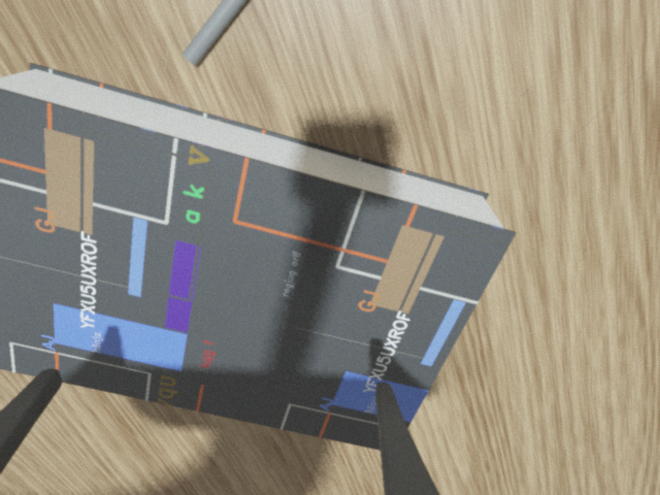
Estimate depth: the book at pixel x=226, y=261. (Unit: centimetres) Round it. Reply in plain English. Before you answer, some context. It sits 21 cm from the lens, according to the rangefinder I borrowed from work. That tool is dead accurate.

The depth is 21 cm.

